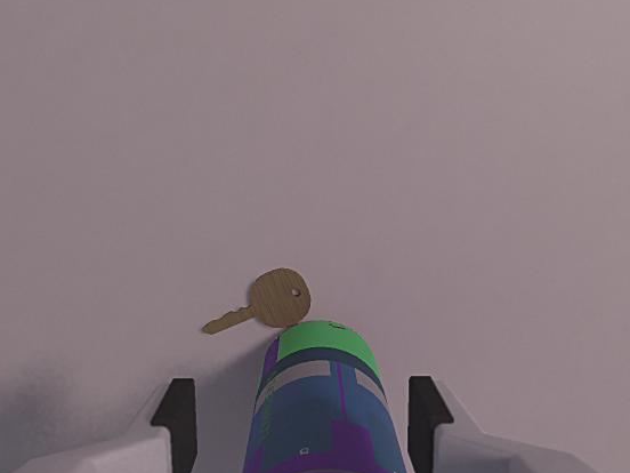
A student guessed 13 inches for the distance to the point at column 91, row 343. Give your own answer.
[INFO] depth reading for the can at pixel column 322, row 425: 6 inches
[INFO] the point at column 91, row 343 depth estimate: 10 inches
